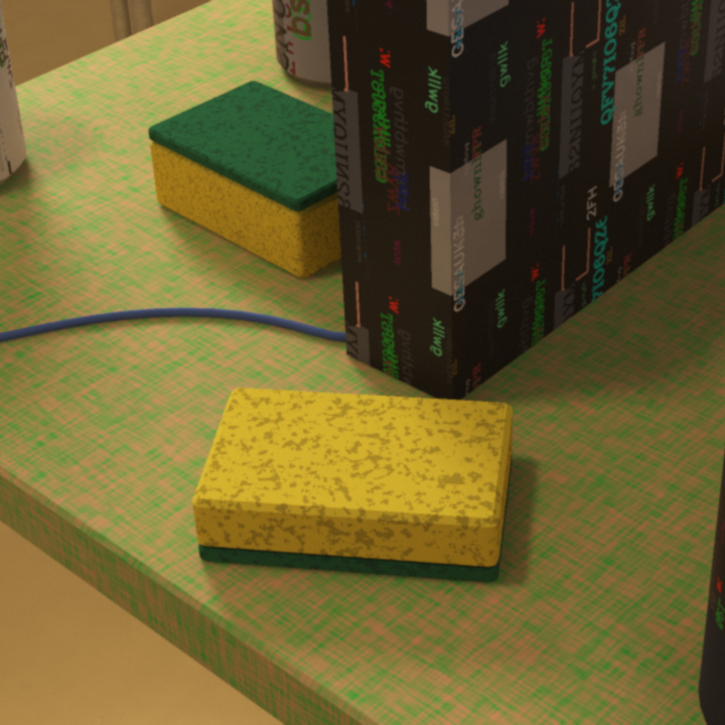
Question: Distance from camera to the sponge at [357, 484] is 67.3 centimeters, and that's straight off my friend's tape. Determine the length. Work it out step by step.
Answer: Distance from the camera ≈ 67.3 cm, as given
Edge pixels: (204, 470), (508, 493)
Span in the image = √((508 - 204)² + (493 - 470)²) = 305 px
Focal length ≈ 1640 px
Physical span = distance from the camera × span in the image / focal length = 67.3 × 305 / 1640 = 12.5 cm
